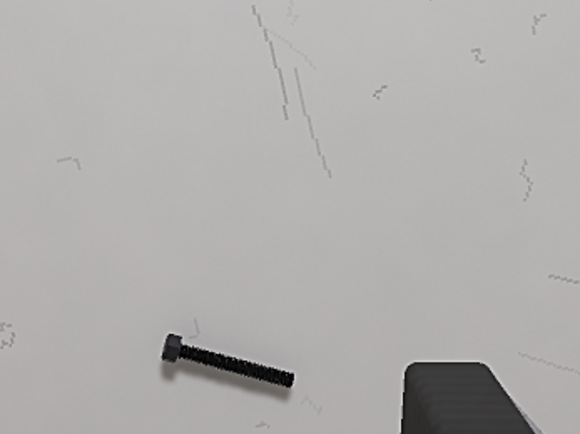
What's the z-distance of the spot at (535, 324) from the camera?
approximately 18.3 cm

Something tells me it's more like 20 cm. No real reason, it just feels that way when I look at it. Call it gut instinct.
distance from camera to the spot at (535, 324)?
approximately 18.3 cm

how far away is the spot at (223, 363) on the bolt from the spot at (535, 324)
approximately 5.8 cm

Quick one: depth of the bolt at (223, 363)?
approximately 17.5 cm

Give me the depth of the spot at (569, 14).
approximately 16.9 cm

